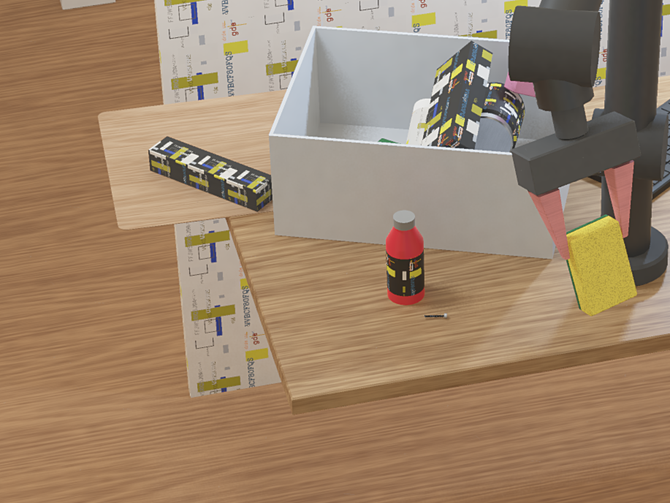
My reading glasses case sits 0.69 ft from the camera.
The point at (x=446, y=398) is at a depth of 15 ft.
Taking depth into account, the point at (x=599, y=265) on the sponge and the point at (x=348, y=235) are 2 ft apart.
